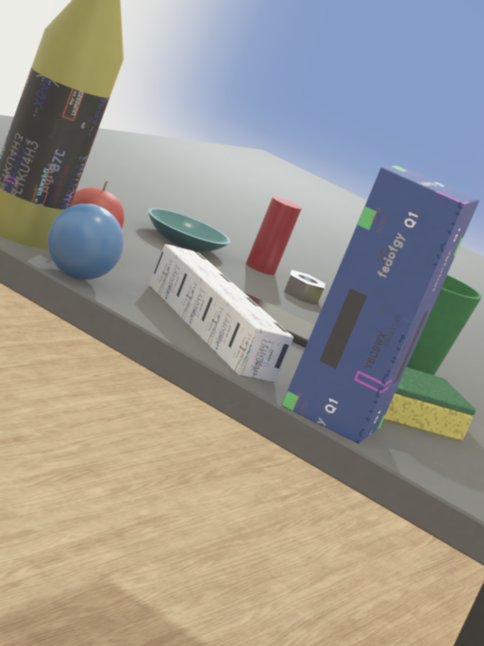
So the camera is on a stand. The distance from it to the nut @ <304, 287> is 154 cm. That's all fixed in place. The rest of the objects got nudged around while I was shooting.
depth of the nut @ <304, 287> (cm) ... 154
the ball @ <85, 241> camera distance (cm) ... 125
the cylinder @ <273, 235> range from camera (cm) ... 159
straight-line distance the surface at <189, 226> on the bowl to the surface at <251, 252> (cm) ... 8
